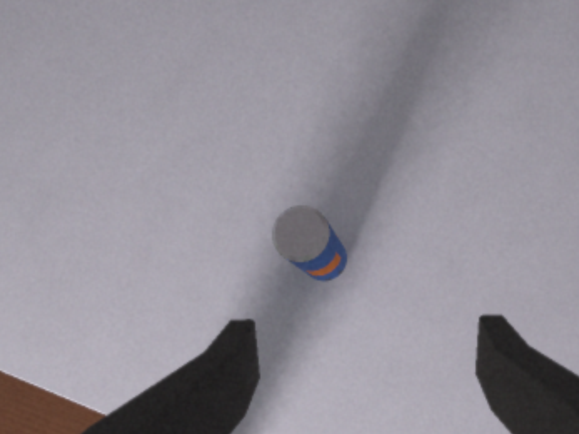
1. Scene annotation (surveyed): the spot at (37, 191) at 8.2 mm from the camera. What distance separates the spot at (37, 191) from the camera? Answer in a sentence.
About 675 mm, going by the photo. Is 8.2 mm a typo?
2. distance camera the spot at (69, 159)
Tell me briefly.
677 mm or so.
